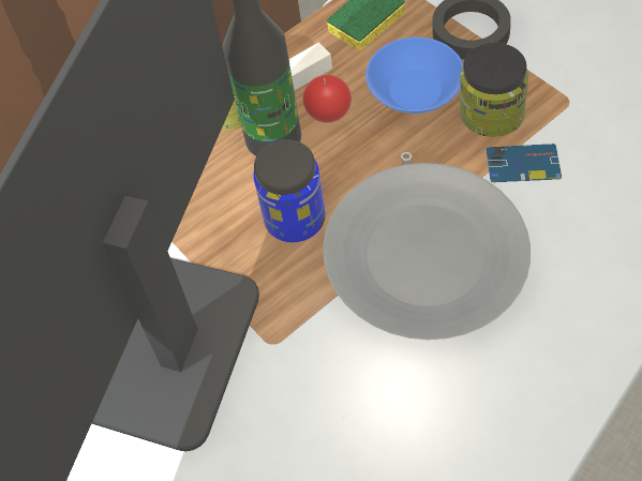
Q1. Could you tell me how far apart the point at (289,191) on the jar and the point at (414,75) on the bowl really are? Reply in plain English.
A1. Roughly 0.315 metres in a straight line.

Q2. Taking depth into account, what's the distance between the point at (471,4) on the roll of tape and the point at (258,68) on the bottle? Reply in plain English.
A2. Roughly 0.399 metres in a straight line.

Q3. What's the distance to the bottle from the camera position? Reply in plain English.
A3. It's about 1.228 metres away.

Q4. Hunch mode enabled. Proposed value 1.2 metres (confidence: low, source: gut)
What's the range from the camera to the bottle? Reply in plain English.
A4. It's about 1.228 metres away.

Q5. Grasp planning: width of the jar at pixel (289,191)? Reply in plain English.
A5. The jar at pixel (289,191): about 0.074 metres.

